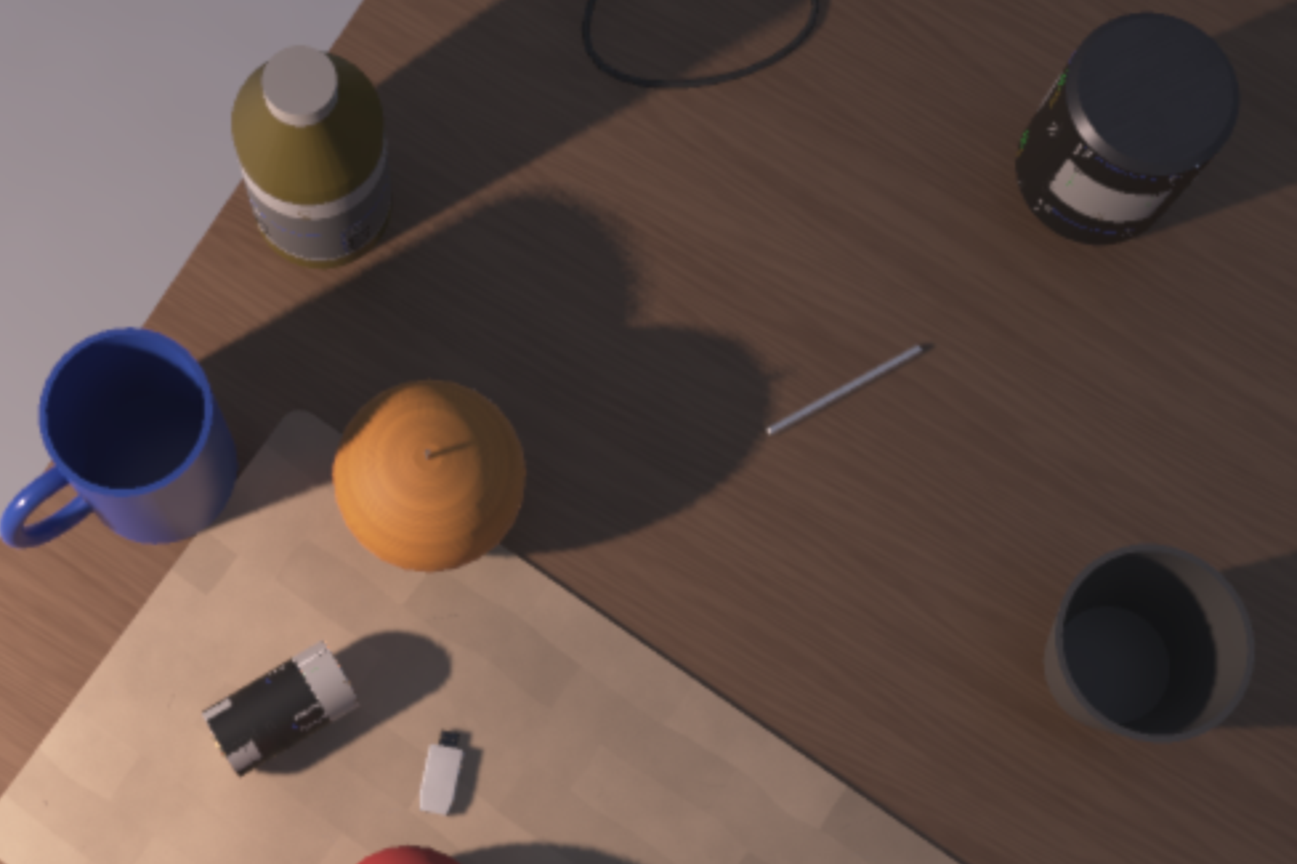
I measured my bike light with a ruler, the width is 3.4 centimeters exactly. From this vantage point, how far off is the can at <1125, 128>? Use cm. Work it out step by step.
Actual span ≈ 7.2 cm
Edges: (1062, 72), (1189, 185)
Span in the image = √((1189 − 1062)² + (185 − 72)²) = 170 px
Focal length ≈ 2460 px
Depth = focal length × actual span / span in the image = 2460 × 7.2 / 170 = 104.2 cm
